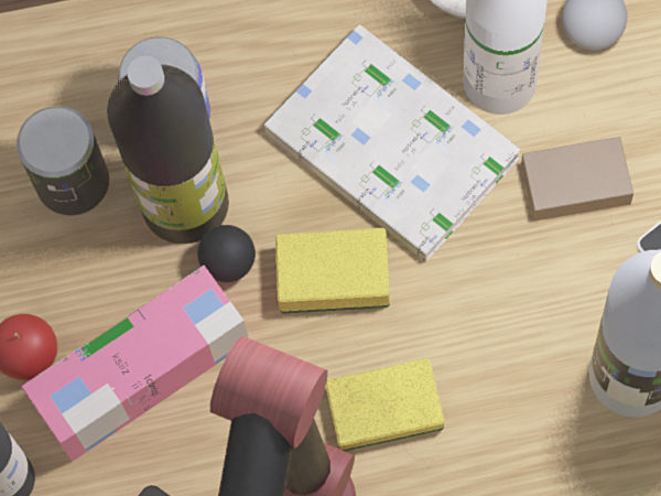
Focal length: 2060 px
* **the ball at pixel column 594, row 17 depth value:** 2.05 m.
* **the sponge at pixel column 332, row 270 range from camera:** 2 m.
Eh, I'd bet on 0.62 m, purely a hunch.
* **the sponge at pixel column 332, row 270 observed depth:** 2 m.
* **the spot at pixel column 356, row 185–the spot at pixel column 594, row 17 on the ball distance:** 0.29 m.
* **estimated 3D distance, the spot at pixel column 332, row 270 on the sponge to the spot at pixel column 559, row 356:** 0.24 m.
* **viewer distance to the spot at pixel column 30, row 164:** 1.98 m.
